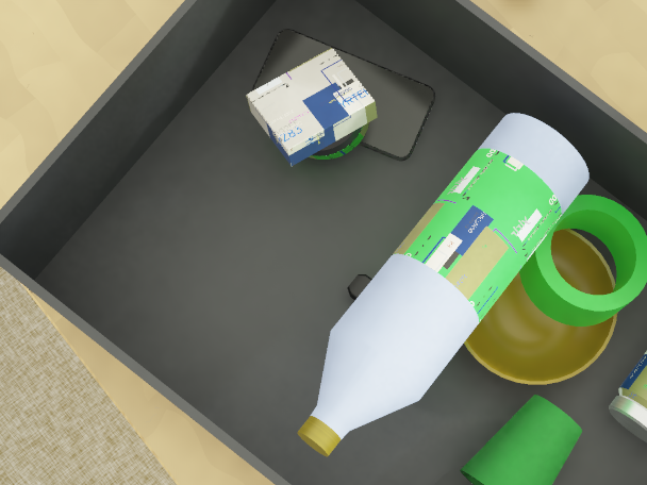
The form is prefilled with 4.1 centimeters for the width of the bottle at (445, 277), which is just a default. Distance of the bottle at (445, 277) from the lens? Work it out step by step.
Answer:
Actual span: about 8.6 cm
Edge pixels: (392, 256), (478, 324)
Span in pixels = sqrt((478 - 392)^2 + (324 - 256)^2) = 110 px
Focal length: about 1450 px
Depth = focal length * actual span / span in pixels = 1450 * 8.6 / 110 = 113.4 cm
